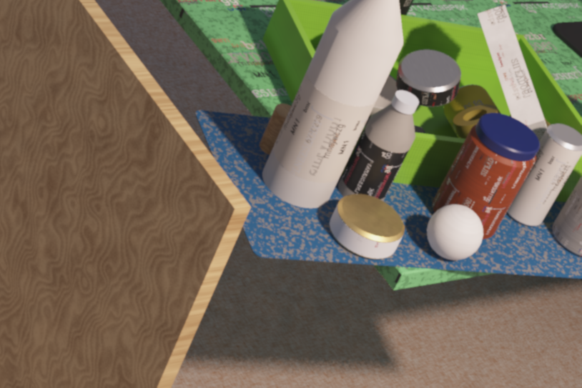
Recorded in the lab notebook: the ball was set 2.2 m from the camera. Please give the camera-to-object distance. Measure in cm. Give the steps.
Depth ≈ 220.0 cm (from the question)
There's nothing to calculate: the depth is 220.0 cm.
